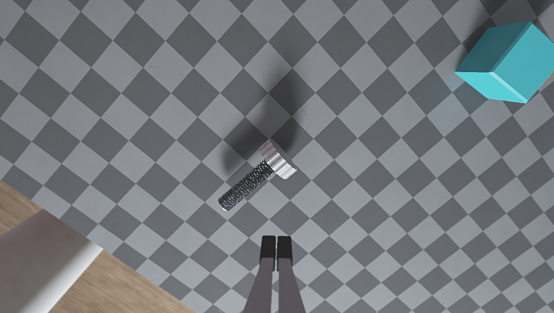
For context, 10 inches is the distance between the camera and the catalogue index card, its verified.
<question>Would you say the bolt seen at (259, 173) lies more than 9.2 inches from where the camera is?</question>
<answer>No</answer>
